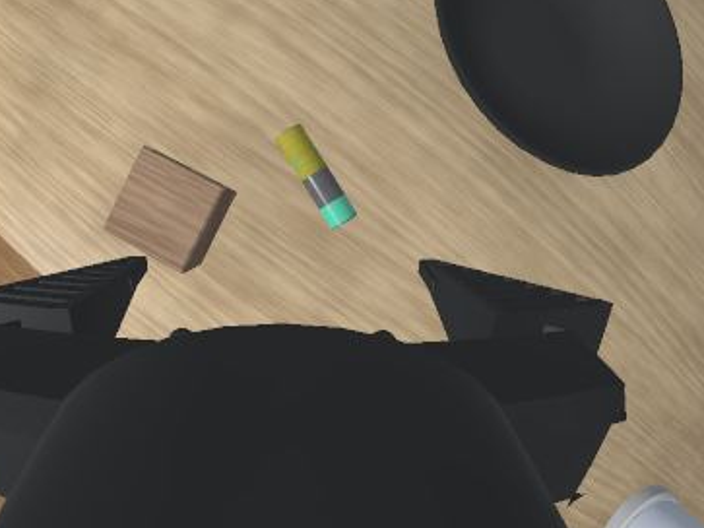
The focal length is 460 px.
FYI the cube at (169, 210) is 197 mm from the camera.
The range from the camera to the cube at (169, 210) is 197 mm.
